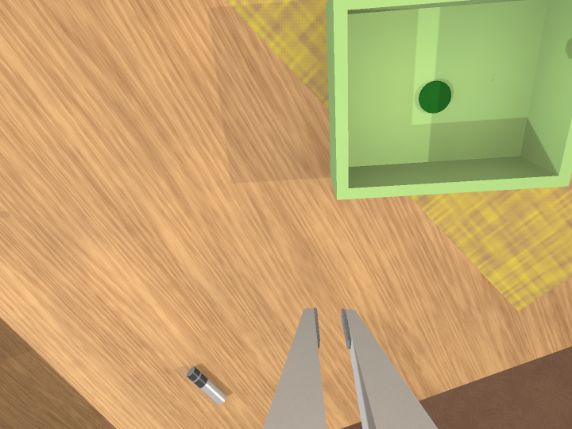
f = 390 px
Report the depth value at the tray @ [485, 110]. About 0.258 meters.
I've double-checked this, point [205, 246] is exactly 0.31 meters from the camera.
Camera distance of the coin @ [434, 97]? About 0.256 meters.
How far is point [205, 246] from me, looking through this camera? 0.31 meters.
